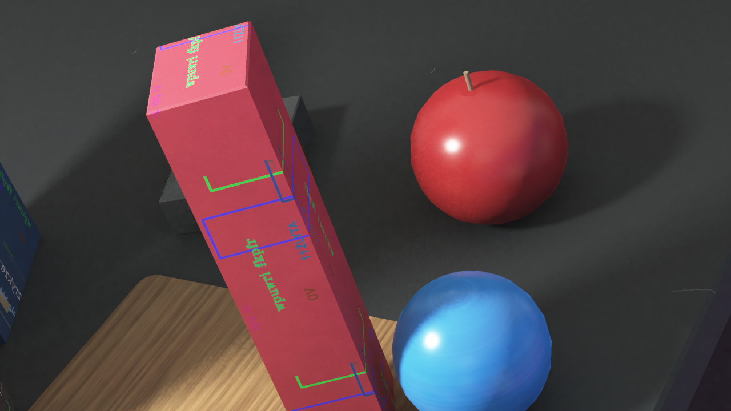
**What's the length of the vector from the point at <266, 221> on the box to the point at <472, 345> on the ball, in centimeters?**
9.9 cm.

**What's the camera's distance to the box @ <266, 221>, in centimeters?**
52.4 cm.

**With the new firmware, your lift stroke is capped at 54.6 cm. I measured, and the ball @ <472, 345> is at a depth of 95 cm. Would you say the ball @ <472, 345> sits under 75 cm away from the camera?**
No.

